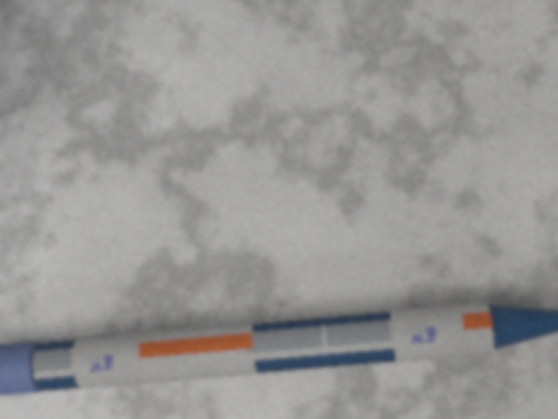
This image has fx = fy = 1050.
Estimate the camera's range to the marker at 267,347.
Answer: 0.233 meters.
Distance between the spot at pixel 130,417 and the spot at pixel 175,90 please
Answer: 0.077 meters.
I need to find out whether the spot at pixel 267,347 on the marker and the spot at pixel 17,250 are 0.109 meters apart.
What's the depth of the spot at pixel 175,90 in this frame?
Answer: 0.248 meters.
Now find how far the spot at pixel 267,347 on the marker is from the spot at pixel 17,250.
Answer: 0.066 meters.
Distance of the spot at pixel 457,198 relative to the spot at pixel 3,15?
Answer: 0.117 meters.
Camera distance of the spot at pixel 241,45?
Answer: 0.247 meters.
